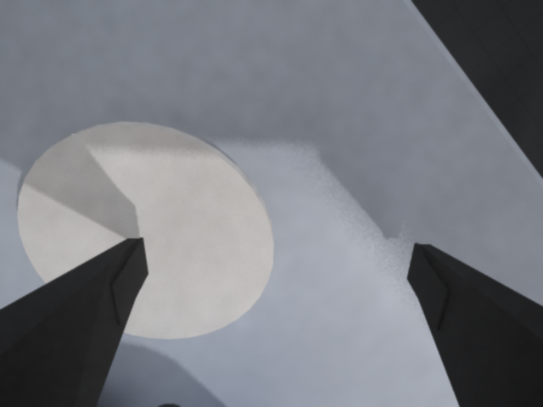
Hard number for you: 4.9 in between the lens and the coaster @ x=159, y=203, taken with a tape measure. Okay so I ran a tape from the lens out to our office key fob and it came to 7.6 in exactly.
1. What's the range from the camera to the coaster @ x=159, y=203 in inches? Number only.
4.9
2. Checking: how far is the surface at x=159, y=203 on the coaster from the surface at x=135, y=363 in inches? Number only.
3.6
